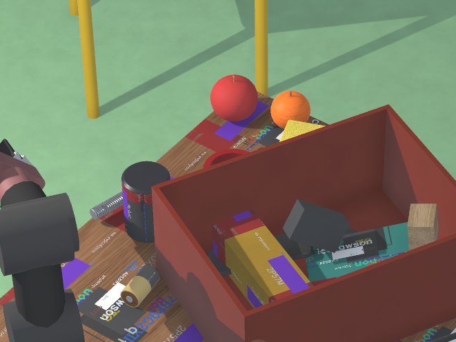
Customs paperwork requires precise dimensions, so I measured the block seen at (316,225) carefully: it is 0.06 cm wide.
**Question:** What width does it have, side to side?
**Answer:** I think there's been a mix-up: it looks like 0.06 meters, not 0.06 cm.

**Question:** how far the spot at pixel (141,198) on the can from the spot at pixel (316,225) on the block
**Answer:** I get 0.28 meters.

